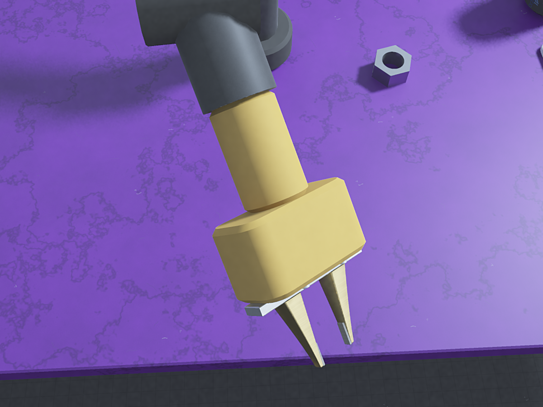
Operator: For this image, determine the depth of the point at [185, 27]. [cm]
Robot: 34 centimetres
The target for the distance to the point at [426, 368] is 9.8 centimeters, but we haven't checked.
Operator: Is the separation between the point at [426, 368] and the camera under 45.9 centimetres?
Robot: Nope
